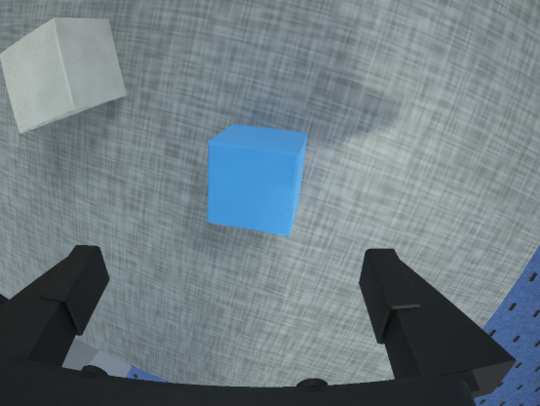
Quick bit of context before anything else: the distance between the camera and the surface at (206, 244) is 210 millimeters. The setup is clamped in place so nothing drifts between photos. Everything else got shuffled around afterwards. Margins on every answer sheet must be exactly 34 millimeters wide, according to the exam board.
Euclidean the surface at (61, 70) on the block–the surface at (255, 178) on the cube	103 millimeters
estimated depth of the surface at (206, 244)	210 millimeters
